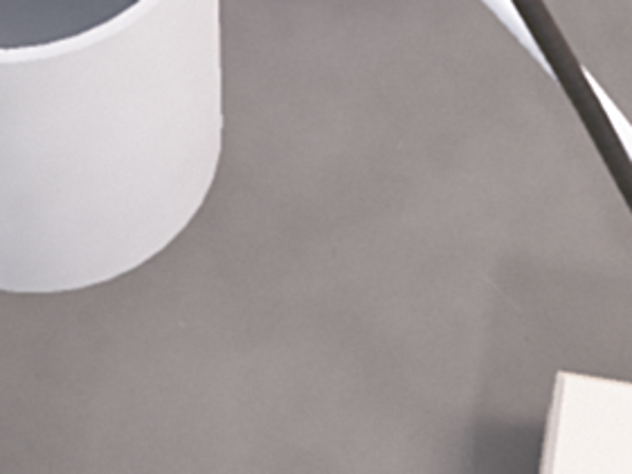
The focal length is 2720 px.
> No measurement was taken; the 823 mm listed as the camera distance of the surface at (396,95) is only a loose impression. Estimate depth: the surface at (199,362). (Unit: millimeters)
657 mm
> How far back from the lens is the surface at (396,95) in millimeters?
692 mm
